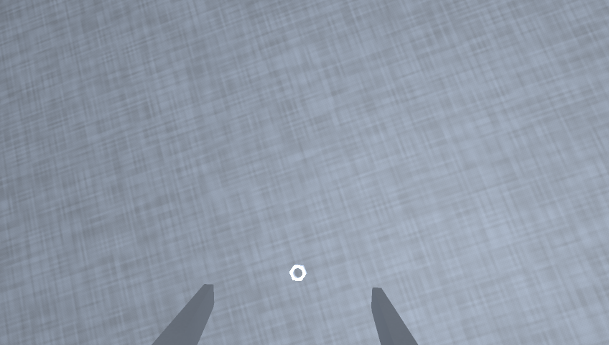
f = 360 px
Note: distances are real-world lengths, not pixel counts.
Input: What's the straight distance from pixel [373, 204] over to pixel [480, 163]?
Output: The distance is about 75 millimeters.
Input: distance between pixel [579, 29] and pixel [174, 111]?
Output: Close to 289 millimeters.
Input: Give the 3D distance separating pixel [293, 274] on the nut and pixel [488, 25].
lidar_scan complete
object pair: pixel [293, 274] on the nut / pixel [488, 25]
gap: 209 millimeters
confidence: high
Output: I get 209 millimeters.
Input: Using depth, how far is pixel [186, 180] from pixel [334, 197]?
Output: It comes to 102 millimeters.
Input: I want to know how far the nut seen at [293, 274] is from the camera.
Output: 225 millimeters.
